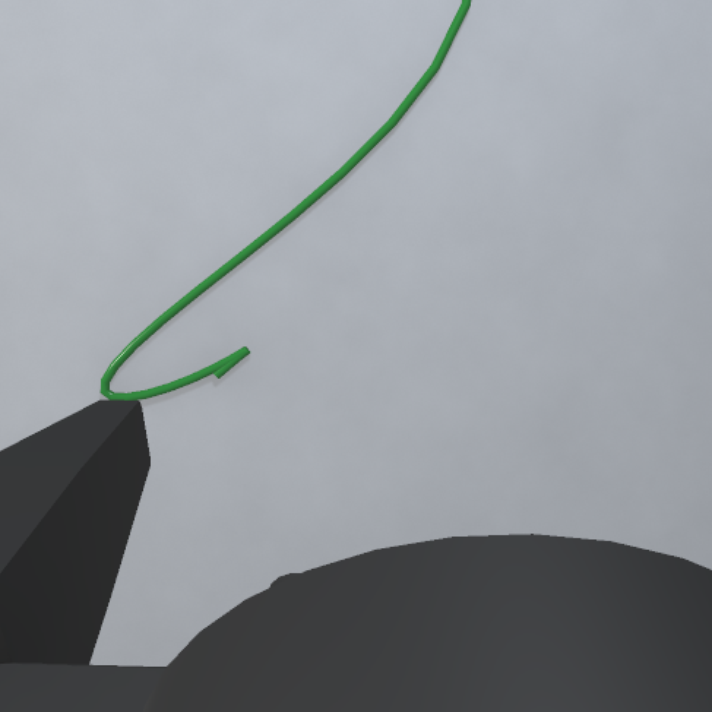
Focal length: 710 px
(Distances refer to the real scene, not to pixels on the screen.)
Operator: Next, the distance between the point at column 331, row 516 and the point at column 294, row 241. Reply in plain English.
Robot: Around 13.9 cm.
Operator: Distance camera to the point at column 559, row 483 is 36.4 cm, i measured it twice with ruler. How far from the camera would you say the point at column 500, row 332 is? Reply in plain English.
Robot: Depth: 35.3 cm.
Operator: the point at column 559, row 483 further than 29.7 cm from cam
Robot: yes
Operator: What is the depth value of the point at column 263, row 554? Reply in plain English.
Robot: The depth is 36 cm.
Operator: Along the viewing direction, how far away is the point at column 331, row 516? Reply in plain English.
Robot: The depth is 36 cm.
